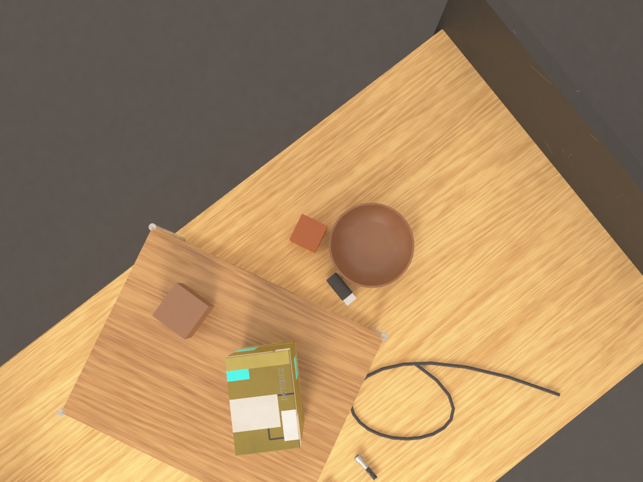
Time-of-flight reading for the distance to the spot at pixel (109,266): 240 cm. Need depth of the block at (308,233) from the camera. 144.7 cm
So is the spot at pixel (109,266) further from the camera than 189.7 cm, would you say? Yes
